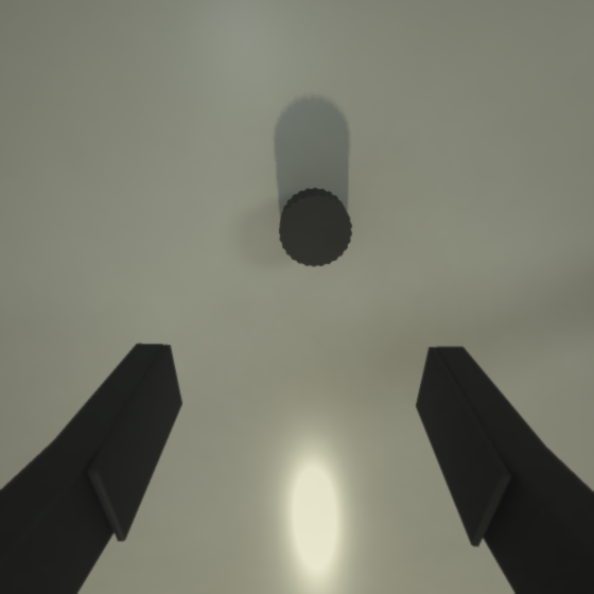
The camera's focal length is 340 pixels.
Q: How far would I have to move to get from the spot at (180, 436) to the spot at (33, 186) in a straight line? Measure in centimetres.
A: 18.6 centimetres.
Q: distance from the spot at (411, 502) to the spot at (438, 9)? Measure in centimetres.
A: 33.5 centimetres.
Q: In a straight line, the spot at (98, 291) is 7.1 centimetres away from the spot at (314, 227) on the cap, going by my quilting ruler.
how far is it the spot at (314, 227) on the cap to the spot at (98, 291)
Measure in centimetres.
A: 7.1 centimetres.
